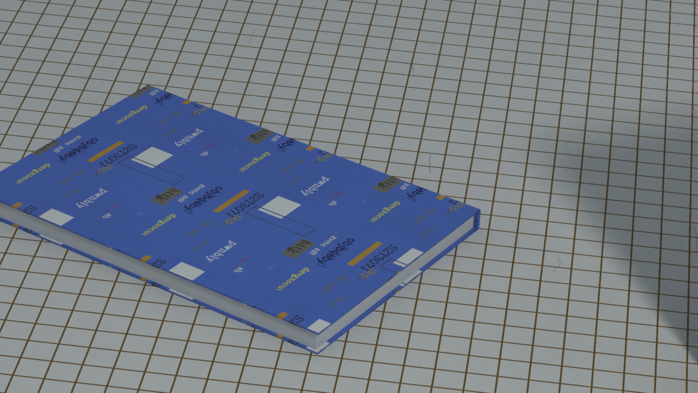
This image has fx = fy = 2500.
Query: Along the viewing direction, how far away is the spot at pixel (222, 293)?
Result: 1088 mm.
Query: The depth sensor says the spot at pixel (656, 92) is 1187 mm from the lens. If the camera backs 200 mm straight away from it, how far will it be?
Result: That comes to 1387 mm.
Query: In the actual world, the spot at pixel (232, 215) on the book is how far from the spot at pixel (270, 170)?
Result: I get 42 mm.
